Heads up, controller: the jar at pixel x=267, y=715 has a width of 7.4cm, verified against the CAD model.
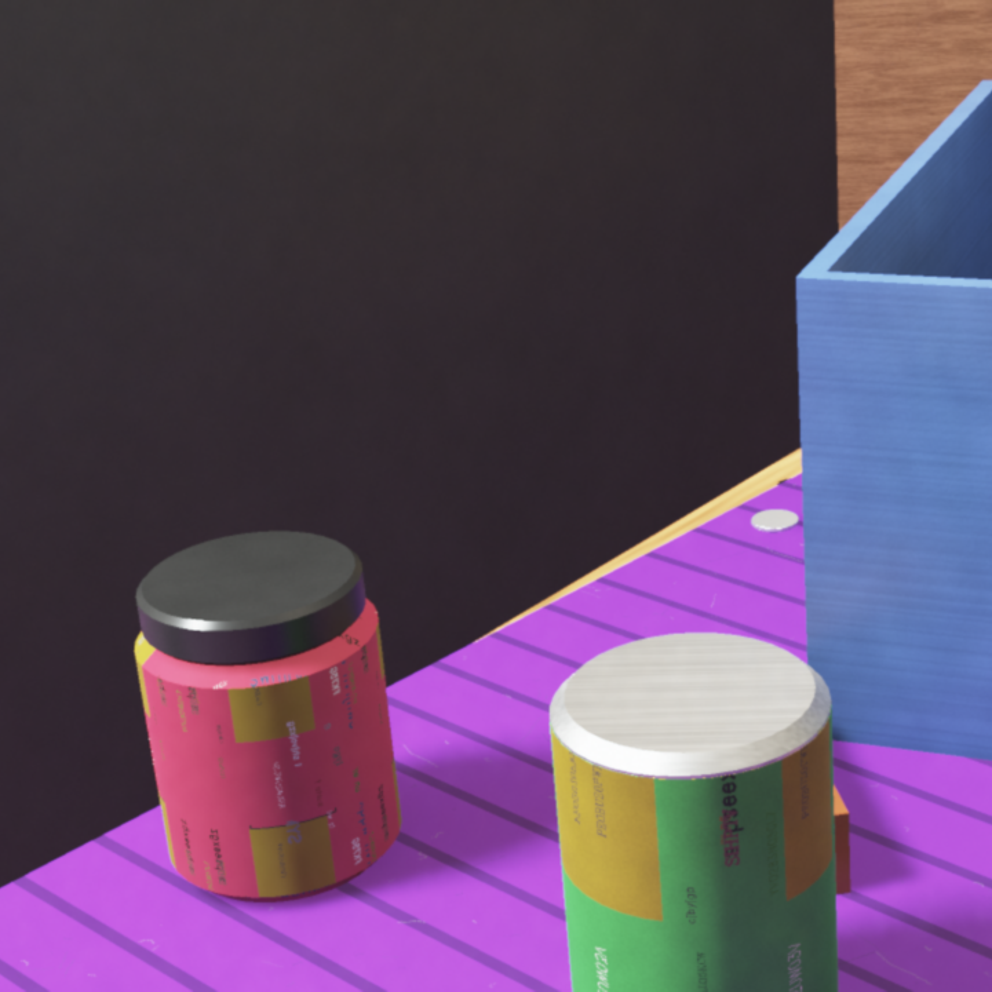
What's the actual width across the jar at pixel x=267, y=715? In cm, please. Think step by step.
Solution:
True size = 7.4 cm (your figure)
So the width is 7.4 cm.
